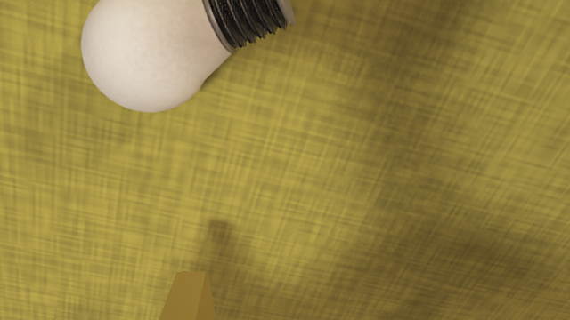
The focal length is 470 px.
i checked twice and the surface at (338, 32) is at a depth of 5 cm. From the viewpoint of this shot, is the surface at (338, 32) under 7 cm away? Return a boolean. true
